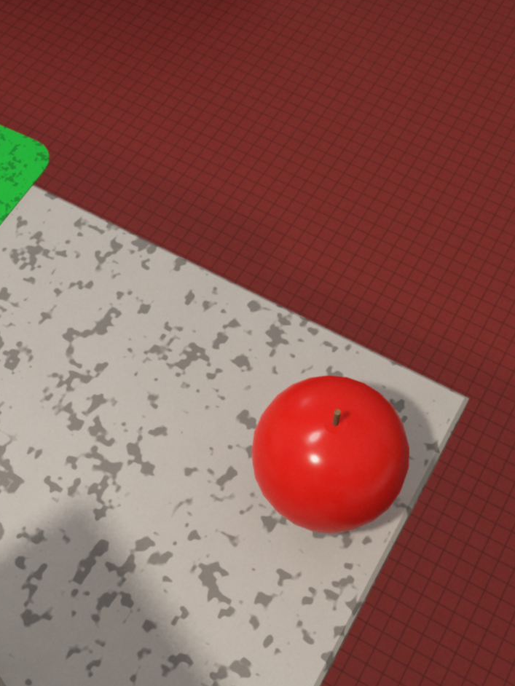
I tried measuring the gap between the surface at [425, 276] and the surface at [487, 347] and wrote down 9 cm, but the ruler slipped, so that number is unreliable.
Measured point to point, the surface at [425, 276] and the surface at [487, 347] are 17 cm apart.
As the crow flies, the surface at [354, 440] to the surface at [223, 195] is 136 cm.
